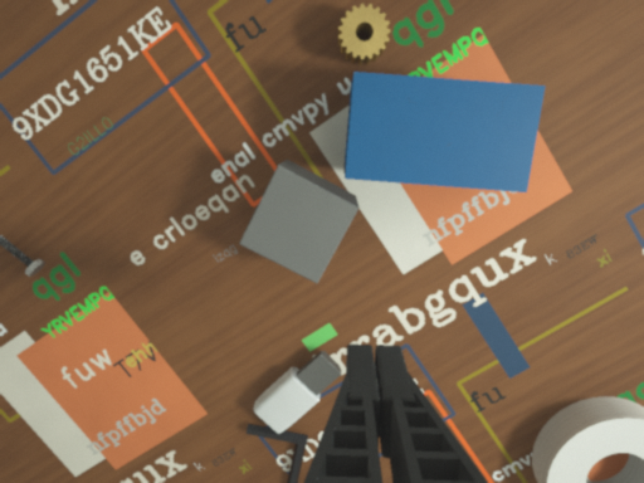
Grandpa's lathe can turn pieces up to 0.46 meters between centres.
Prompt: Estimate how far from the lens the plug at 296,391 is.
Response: Roughly 0.238 meters.

